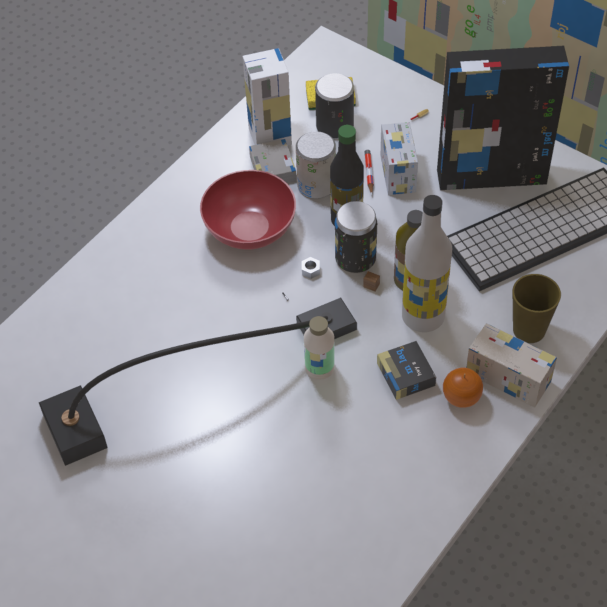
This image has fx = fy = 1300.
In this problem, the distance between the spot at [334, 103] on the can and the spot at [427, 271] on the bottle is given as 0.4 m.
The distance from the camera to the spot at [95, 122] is 2.9 m.
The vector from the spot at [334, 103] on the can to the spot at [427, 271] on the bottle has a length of 0.4 m.
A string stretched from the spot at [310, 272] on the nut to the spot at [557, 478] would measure 0.8 m.
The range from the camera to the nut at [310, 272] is 1.9 m.
